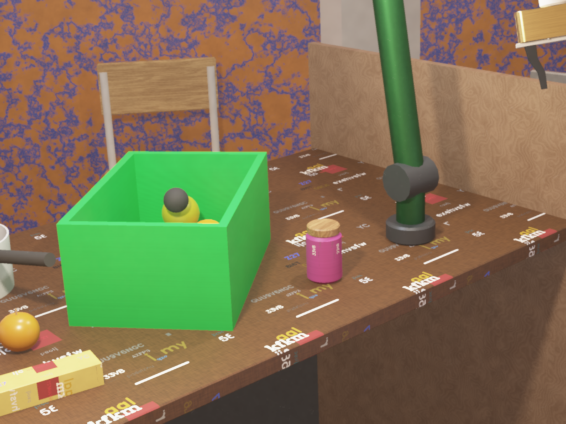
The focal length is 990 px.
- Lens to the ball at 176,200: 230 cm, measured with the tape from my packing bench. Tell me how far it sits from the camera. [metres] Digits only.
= 2.3
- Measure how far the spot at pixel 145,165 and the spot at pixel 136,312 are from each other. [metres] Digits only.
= 0.53
